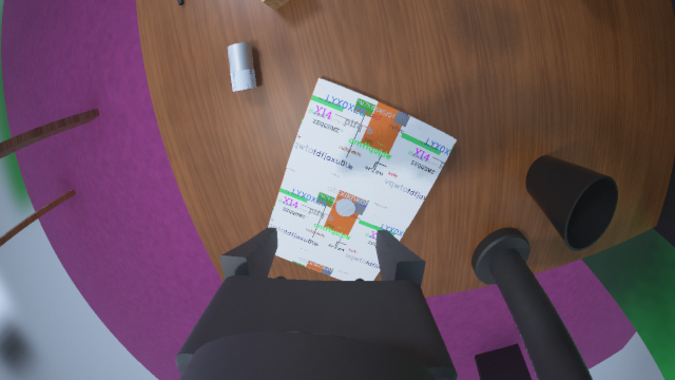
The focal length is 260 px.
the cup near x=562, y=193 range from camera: 18.6 cm.
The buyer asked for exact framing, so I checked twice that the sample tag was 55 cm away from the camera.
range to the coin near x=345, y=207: 29 cm.
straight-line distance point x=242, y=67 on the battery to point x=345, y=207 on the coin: 18.8 cm.
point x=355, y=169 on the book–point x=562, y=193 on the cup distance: 22.1 cm.
